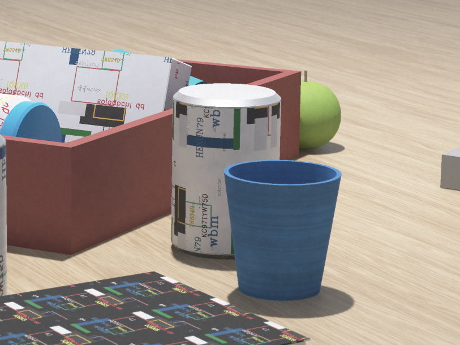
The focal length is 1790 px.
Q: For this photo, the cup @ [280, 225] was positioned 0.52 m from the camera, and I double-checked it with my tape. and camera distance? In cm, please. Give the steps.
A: Depth ≈ 52.0 cm (your figure)
Answer: 52.0 cm
